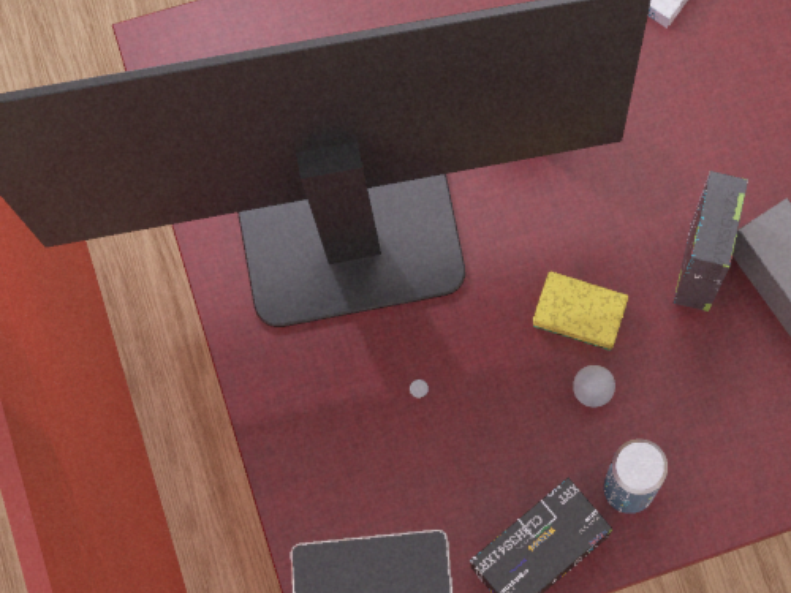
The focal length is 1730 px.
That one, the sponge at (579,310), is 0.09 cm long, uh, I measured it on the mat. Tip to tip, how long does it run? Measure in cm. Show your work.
0.09 cm can't be right, so I'll go by the picture.
Depth ≈ 177.1 cm
Opposite edges: (539, 298), (619, 323)
Apparent span = sqrt((619 - 539)^2 + (323 - 298)^2) = 84 px
Actual span = depth * apparent span / focal length = 177.1 * 84 / 1730 = 8.6 cm
